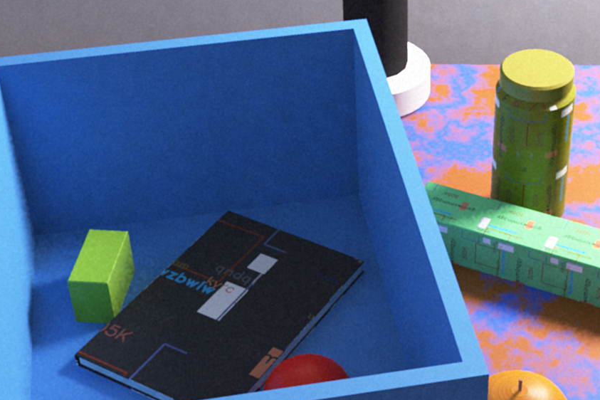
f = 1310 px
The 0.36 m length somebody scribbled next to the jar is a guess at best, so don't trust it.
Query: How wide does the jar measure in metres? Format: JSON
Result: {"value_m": 0.063}
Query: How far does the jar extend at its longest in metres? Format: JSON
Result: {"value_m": 0.131}
